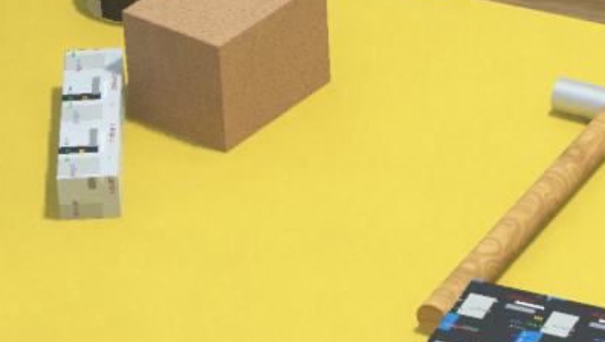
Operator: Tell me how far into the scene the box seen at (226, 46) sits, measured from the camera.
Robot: Measured from the camera, the box seen at (226, 46) is 2.58 m away.
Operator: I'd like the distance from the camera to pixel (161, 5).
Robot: Pixel (161, 5) has a depth from the camera of 2.63 m.
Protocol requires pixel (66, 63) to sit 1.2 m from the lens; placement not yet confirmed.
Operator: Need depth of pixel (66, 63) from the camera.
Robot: The distance from the camera to pixel (66, 63) is 2.67 m.
